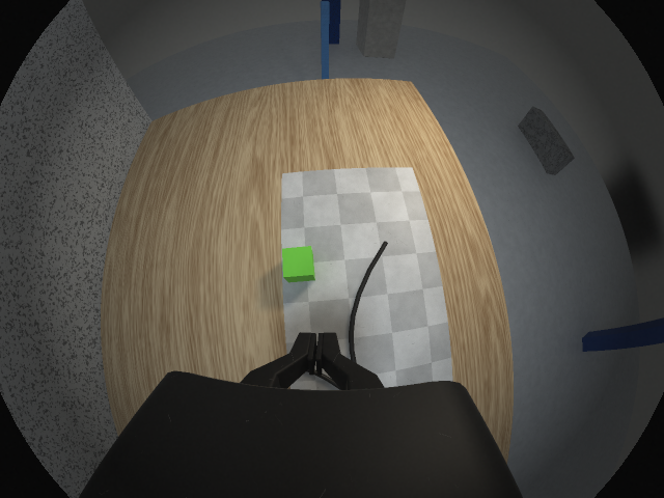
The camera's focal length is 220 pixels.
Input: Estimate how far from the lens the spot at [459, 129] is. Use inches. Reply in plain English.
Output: That's 56.8 in.
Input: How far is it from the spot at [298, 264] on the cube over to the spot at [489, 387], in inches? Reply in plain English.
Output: They're about 14.2 in apart.
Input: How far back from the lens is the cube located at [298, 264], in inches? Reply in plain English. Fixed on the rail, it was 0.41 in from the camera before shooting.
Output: I think there's been a mix-up: it looks like 10.9 in, not 0.41 in.
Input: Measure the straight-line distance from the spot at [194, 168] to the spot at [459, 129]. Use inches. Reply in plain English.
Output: Roughly 73.7 in in a straight line.
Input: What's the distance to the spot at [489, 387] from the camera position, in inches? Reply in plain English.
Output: 9.9 in.
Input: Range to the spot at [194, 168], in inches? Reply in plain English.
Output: That's 14.8 in.
